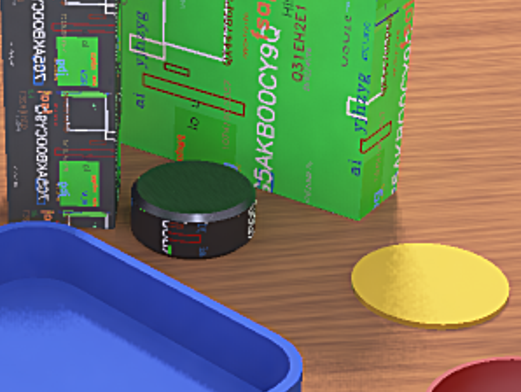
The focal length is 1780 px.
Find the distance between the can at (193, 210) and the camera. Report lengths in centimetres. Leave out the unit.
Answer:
117.4
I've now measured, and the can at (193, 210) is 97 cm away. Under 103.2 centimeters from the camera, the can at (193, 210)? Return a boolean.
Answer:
True
